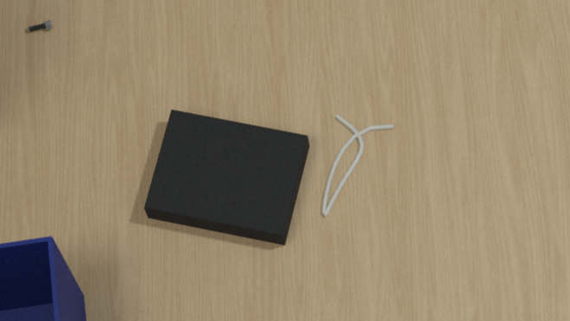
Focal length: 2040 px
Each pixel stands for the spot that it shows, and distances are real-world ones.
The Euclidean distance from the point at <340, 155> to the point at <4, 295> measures 1 ft.
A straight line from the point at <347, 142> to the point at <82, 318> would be 1 ft long.
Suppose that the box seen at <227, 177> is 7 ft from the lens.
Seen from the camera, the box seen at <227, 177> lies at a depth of 7 ft.
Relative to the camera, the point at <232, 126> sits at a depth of 7 ft.
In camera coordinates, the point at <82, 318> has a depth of 7 ft.
